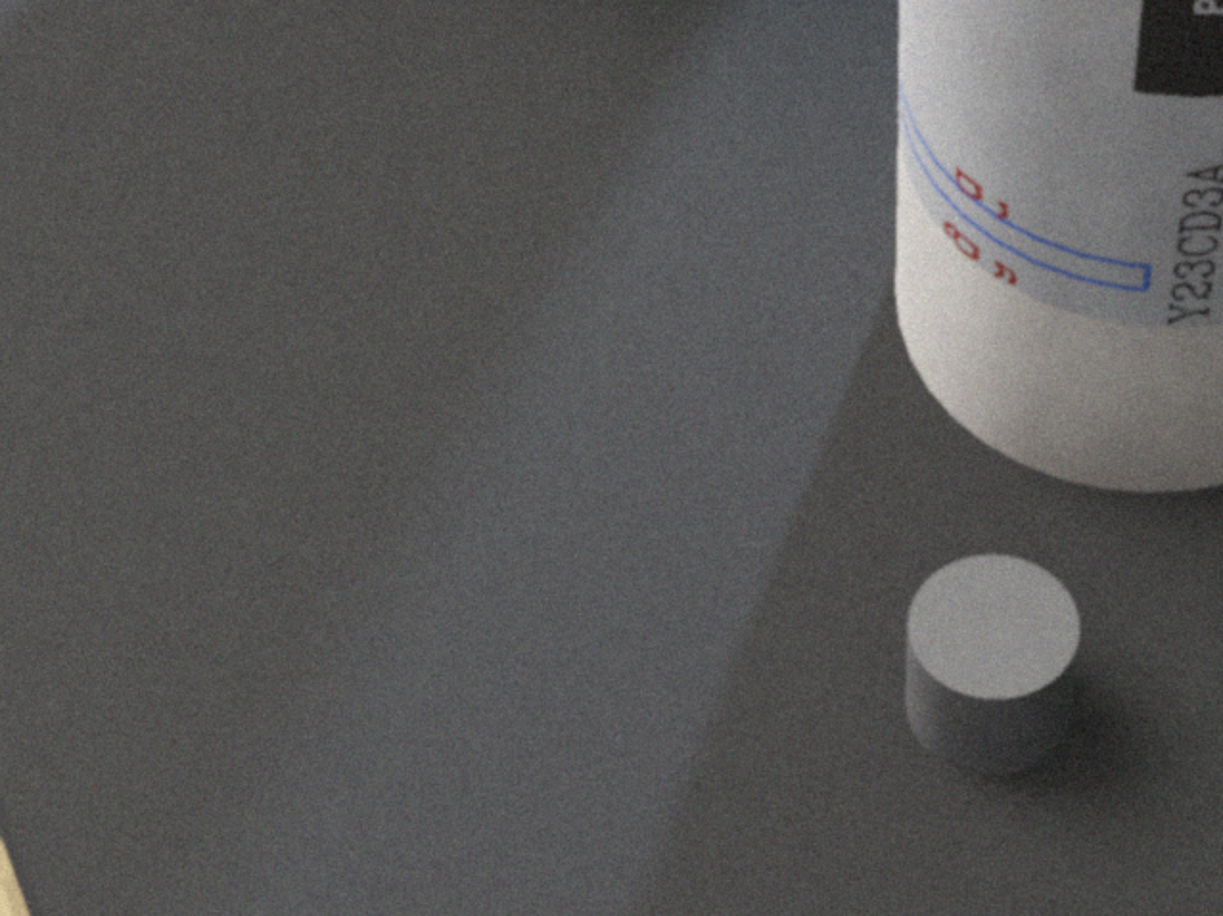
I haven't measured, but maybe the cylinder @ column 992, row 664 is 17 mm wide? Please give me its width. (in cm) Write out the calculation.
Distance ≈ 46.4 cm
Opposite edges: (907, 664), (1074, 664)
Size in pixels = 1074 - 907 = 167 px
Focal length ≈ 3360 px
Real size = distance · size in pixels / focal length = 46.4 · 167 / 3360 = 2.3 cm
